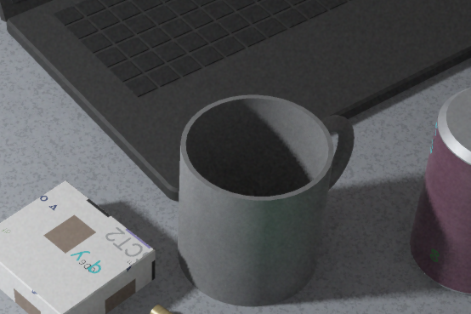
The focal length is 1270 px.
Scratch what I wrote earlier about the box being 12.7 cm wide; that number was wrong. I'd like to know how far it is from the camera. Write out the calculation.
Real span ≈ 8.5 cm
Opposite edges: (14, 214), (117, 304)
Apparent span = √((117 − 14)² + (304 − 214)²) = 137 px
Distance from the camera = focal length × real span ÷ apparent span = 1270 × 8.5 ÷ 137 = 78.8 cm
